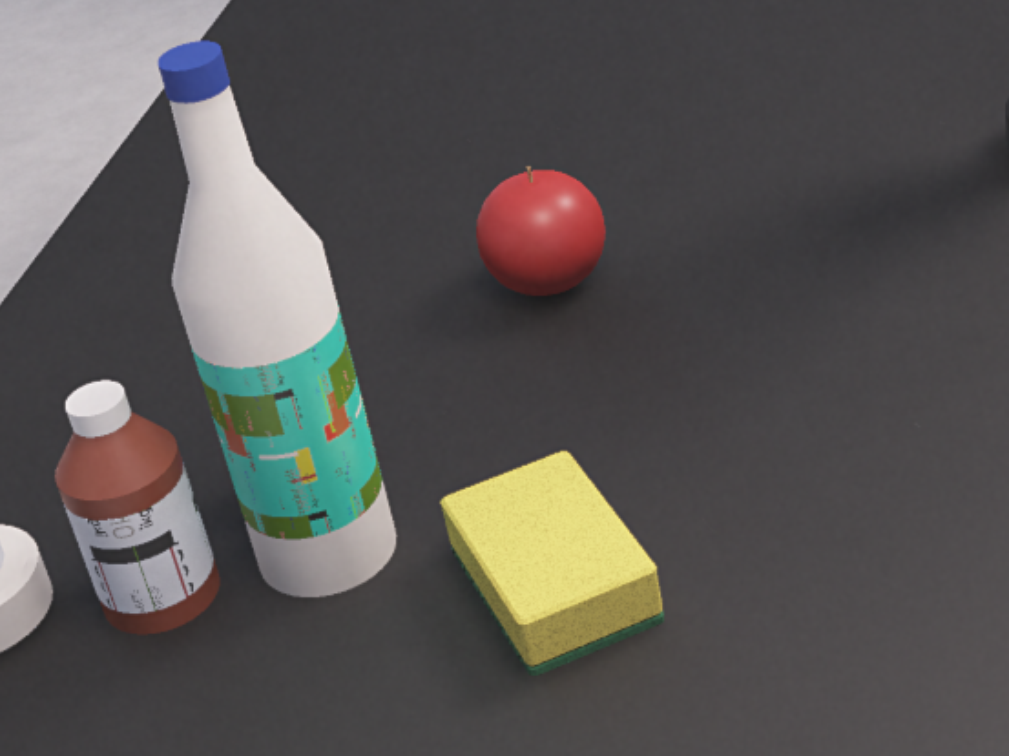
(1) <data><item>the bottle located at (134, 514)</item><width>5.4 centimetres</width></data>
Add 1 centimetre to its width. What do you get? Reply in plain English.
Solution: Going by the figure you gave, it's 6.4 centimetres.
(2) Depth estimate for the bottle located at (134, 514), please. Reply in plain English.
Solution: The camera sees the bottle located at (134, 514) at a depth of 87.2 centimetres.
